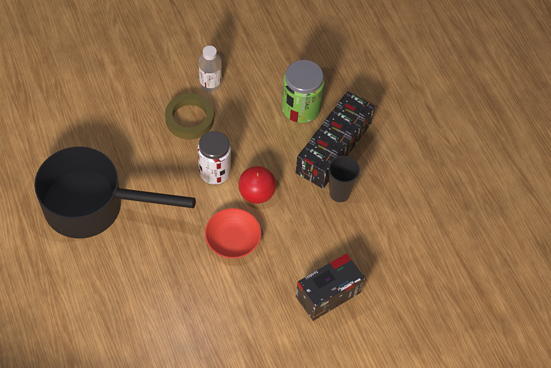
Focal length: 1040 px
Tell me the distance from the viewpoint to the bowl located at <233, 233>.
~2.19 metres
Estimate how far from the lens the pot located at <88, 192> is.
~2.23 metres
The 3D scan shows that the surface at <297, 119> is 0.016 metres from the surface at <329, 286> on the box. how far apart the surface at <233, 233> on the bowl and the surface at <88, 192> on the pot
~0.32 metres
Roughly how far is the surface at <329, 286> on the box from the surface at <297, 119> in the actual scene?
About 0.44 metres, going by the photo. Is 0.016 metres a typo?
